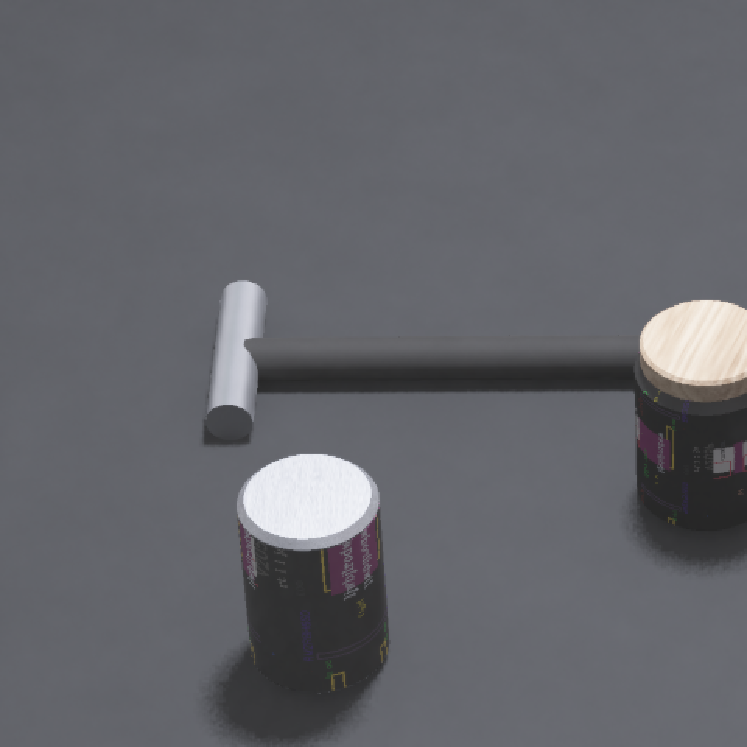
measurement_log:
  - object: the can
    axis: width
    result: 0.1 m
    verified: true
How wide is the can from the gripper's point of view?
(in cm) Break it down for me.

Actual size = 10.0 cm (given)
No estimate is needed, so the answer is 10.0 cm.
